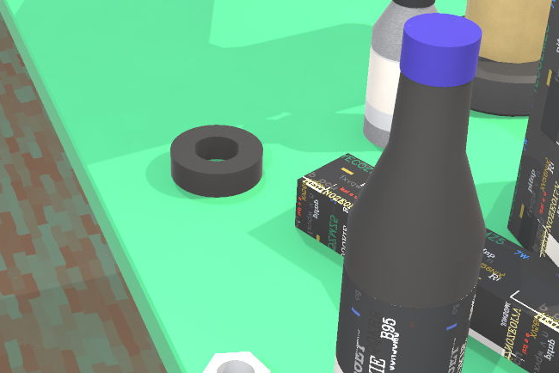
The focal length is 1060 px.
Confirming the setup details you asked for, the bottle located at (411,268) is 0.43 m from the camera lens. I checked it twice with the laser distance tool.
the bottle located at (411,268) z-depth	0.43 m
